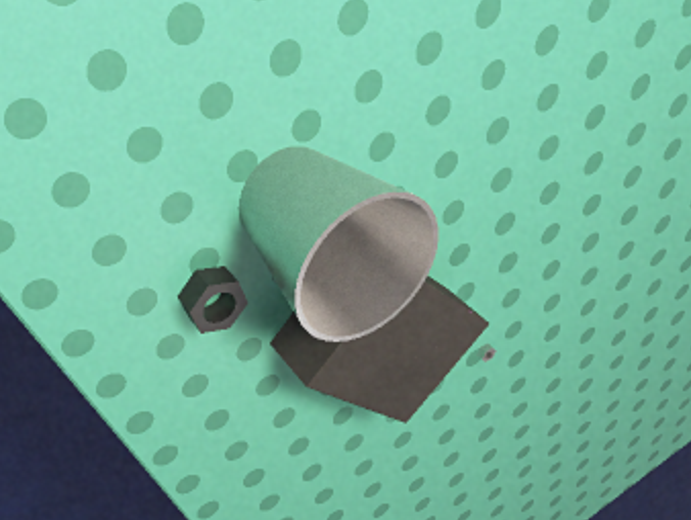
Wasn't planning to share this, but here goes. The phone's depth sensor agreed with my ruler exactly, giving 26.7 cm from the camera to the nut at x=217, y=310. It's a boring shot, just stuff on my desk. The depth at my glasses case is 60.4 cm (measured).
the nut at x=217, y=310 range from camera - 26.7 cm
